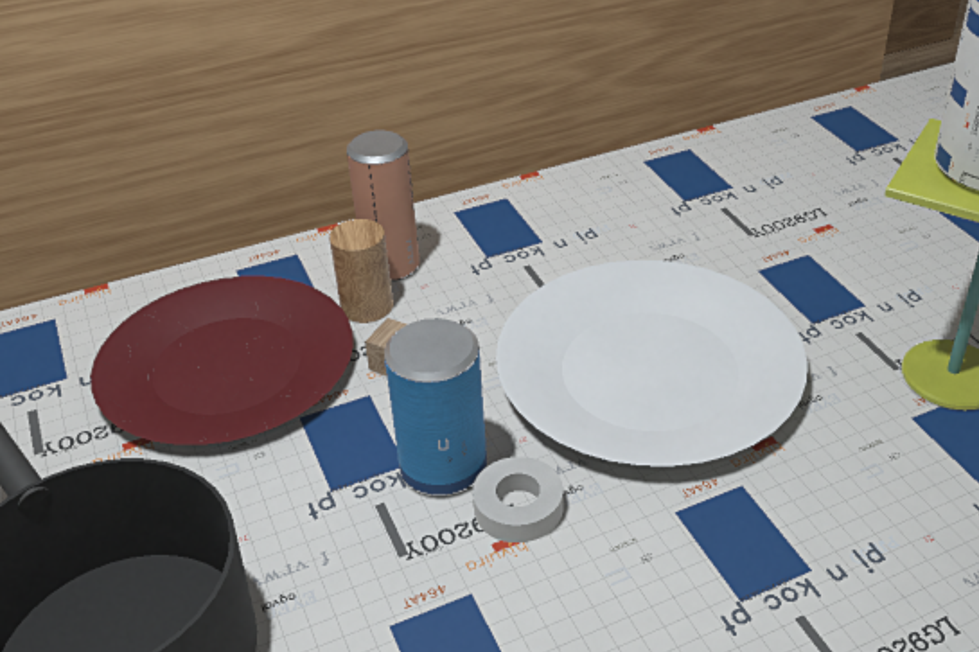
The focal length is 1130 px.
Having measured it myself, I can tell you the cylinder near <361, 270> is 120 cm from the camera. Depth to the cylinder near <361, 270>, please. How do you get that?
Distance from the camera = 120.0 cm (given)
So the depth is 120.0 cm.
